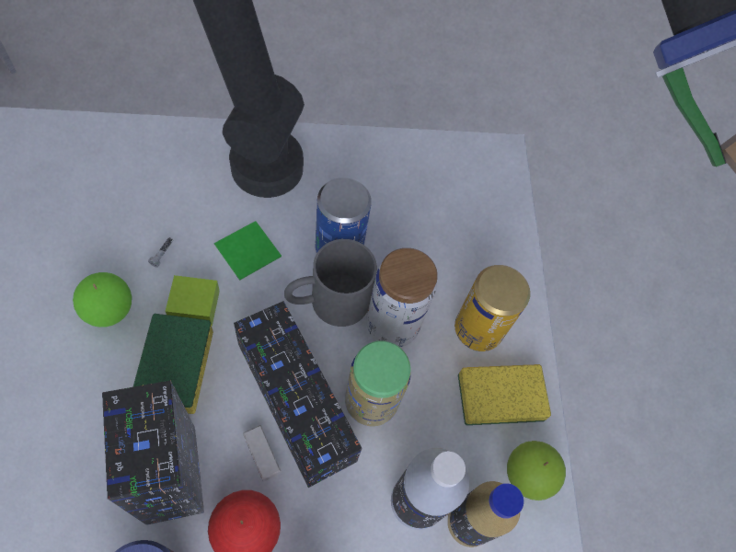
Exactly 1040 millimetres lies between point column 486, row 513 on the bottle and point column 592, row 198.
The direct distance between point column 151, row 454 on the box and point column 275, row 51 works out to 1225 millimetres.
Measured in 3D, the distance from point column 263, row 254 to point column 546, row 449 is 343 millimetres.
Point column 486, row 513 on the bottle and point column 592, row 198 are 1040 millimetres apart.
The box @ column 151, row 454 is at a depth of 488 millimetres.
